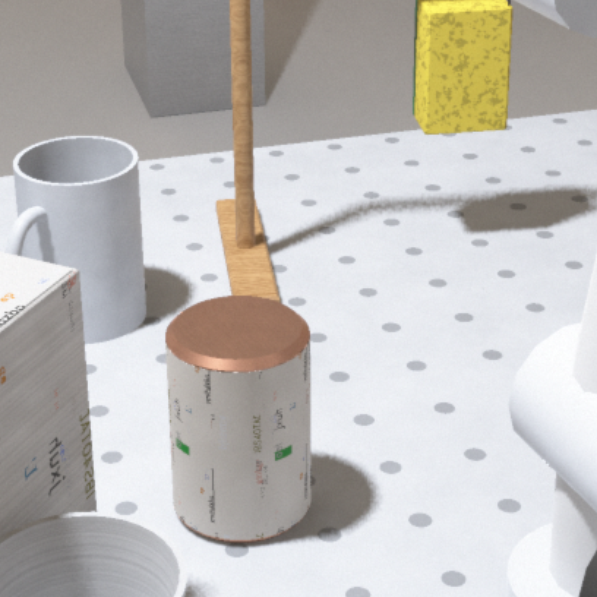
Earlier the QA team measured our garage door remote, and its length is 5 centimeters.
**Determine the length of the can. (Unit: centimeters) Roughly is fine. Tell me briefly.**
The overall length of the can works out to 13 centimeters.

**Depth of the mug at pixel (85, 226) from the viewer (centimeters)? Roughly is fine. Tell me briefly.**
The range from the camera to the mug at pixel (85, 226) is 96 centimeters.

